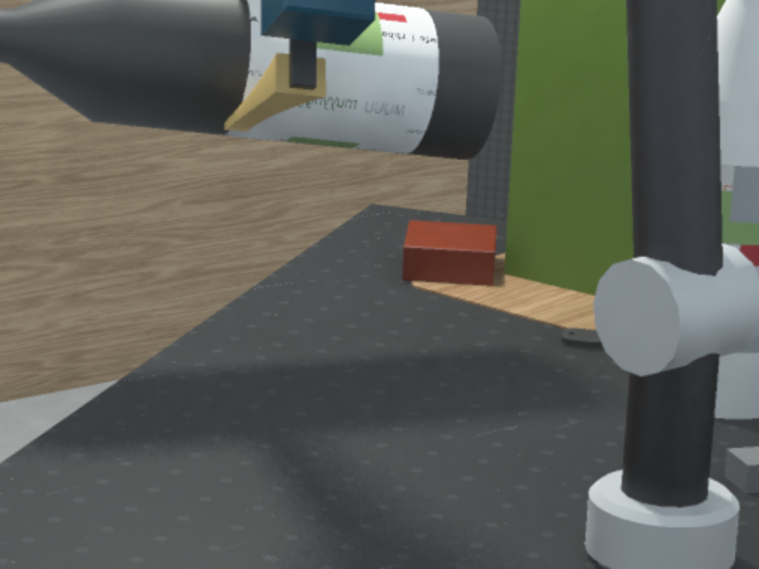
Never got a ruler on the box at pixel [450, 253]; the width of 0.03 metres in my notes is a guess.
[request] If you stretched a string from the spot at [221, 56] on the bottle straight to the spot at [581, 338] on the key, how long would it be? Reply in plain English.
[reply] The spot at [221, 56] on the bottle and the spot at [581, 338] on the key are 0.32 metres apart.
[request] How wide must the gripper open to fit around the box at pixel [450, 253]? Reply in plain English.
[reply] The box at pixel [450, 253] has a width of 0.06 metres.
